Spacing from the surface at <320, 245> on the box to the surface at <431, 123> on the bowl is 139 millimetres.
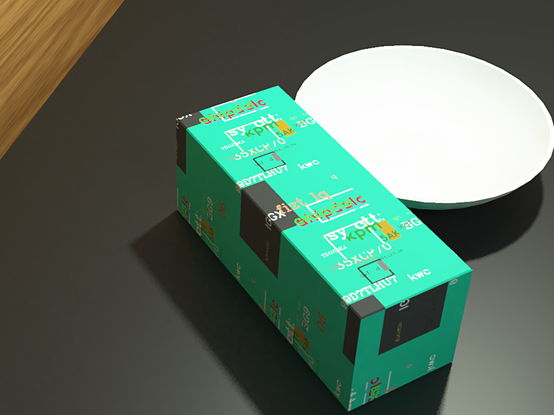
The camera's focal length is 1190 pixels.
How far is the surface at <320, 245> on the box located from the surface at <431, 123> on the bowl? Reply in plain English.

Measured in 3D, the distance from the surface at <320, 245> on the box to the surface at <431, 123> on the bowl is 139 millimetres.

